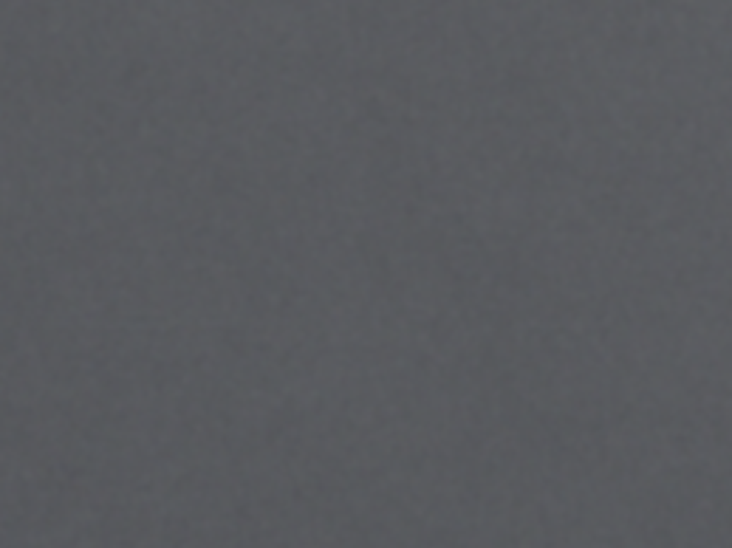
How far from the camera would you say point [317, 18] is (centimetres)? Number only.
40.8
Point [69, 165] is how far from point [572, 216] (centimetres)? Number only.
11.7
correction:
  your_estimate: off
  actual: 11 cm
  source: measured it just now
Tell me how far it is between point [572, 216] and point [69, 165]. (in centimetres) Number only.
11
